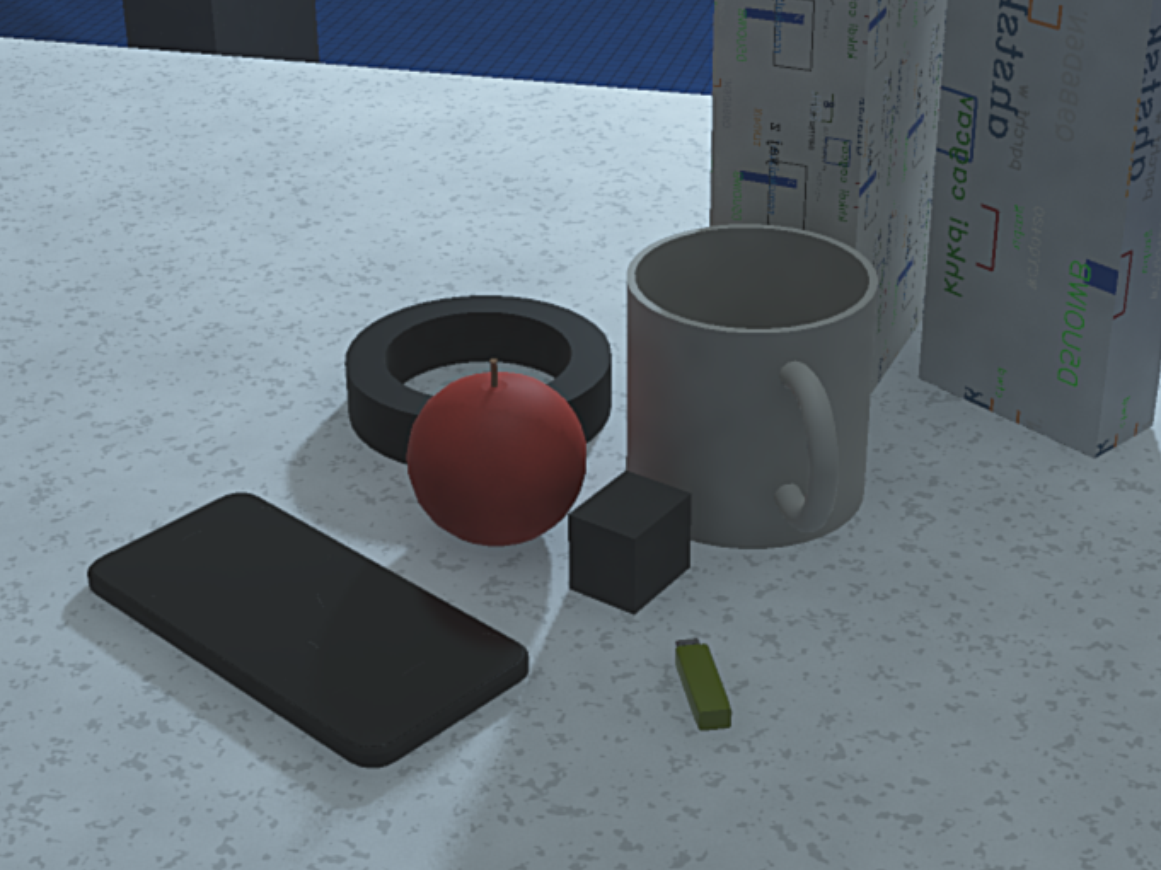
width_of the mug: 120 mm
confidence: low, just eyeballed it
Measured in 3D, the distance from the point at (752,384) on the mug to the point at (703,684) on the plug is 111 mm.
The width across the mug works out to 87 mm.
